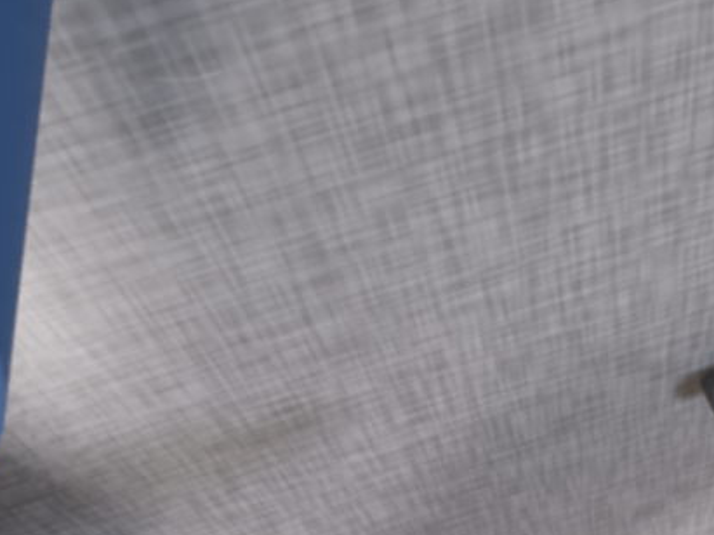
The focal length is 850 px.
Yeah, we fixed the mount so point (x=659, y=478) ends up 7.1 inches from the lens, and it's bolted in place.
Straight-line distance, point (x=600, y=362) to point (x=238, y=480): 2.6 inches.
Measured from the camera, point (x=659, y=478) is 7.1 inches away.
